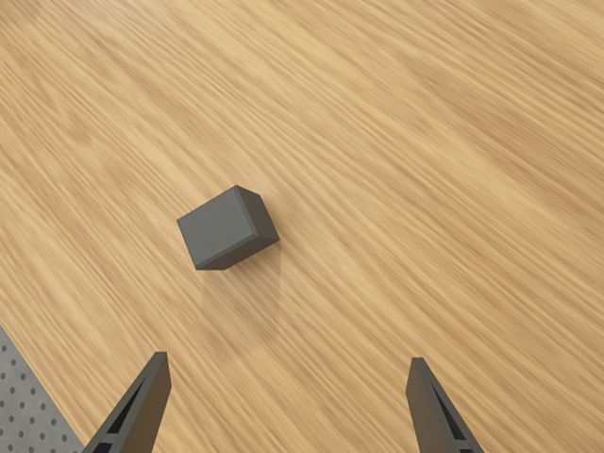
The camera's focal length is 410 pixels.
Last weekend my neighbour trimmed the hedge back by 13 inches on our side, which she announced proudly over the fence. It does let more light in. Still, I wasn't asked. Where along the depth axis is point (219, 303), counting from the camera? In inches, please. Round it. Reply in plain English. It's 8 inches away.
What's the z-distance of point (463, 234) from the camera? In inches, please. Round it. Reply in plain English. The camera is 7 inches from point (463, 234).
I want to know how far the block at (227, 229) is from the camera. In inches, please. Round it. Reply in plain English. It's 7 inches away.
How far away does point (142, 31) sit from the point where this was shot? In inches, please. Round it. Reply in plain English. Estimated at 9 inches.
